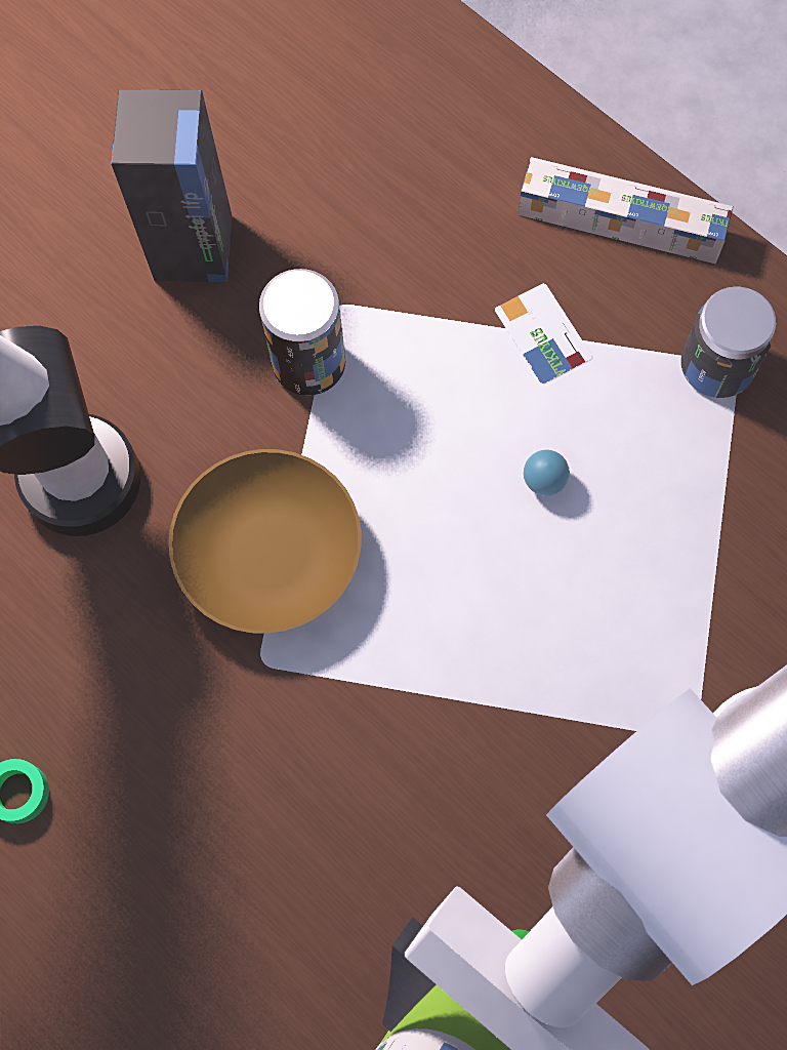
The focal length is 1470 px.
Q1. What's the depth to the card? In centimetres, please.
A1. 132.9

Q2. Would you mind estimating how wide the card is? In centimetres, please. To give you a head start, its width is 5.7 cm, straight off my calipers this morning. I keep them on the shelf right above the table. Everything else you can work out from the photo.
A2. 5.7

